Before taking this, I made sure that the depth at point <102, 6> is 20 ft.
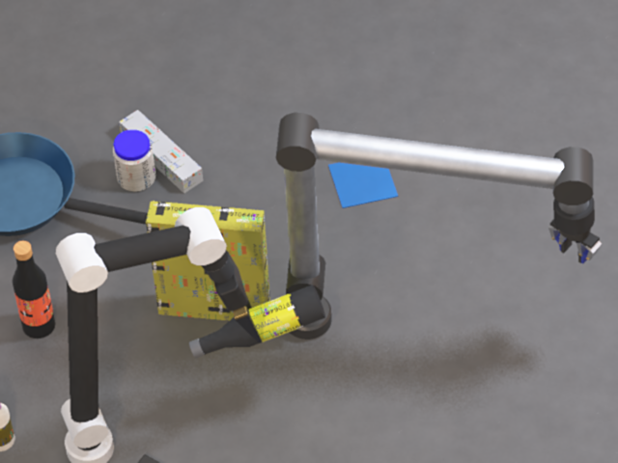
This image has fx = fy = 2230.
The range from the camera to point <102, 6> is 20 ft.
